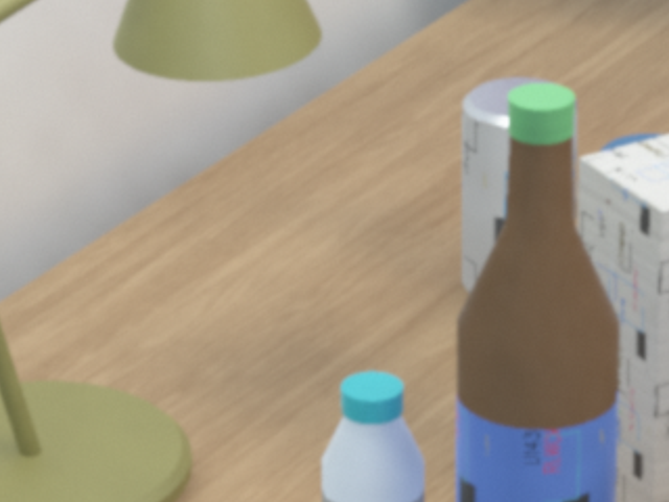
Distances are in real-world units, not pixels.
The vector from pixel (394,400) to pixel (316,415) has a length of 0.27m.
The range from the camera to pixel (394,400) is 1.7m.
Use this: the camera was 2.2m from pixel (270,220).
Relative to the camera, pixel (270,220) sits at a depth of 2.2m.
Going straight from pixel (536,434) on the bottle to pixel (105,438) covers 0.35m.
